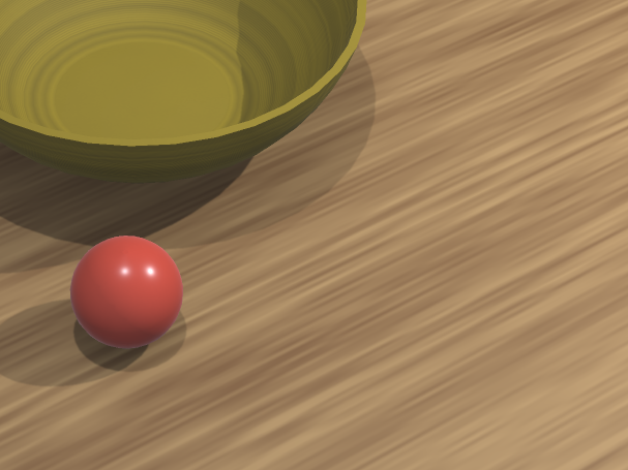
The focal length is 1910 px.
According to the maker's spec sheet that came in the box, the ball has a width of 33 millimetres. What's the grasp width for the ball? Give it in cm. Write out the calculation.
Real size ≈ 3.3 cm (as stated)
No estimate is needed, so the answer is 3.3 cm.
